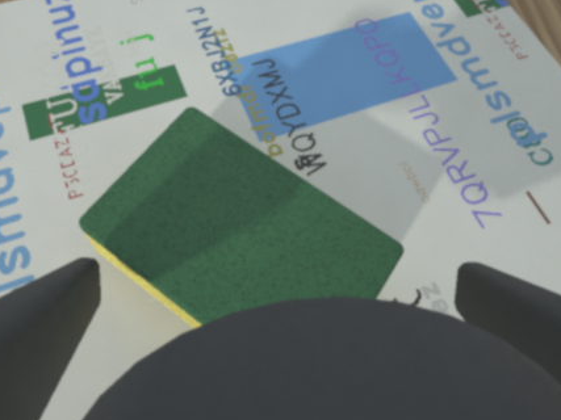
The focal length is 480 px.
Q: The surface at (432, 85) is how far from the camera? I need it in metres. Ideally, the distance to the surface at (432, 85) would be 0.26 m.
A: Approx. 0.231 m
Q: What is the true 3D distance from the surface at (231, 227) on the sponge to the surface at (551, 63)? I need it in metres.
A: Approx. 0.189 m
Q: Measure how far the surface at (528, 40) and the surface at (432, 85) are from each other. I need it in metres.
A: Approx. 0.063 m
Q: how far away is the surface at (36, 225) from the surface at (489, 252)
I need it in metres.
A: Approx. 0.179 m
